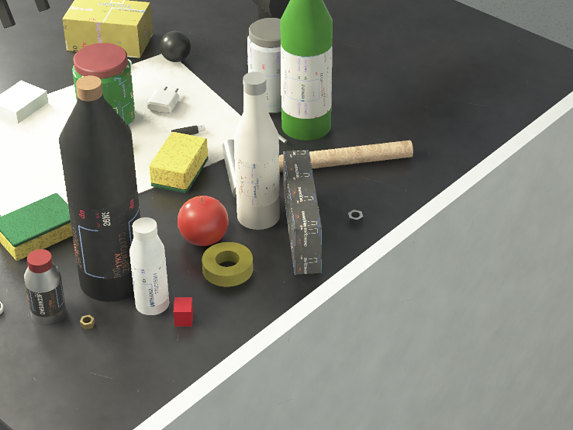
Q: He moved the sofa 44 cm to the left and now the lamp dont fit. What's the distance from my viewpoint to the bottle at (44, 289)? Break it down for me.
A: Physical size ≈ 4.3 cm
Edges: (26, 290), (61, 284)
Size in the image = √((61 - 26)² + (290 - 284)²) = 36 px
Focal length ≈ 1250 px
Depth = focal length · physical size / size in the image = 1250 · 4.3 / 36 = 149.3 cm
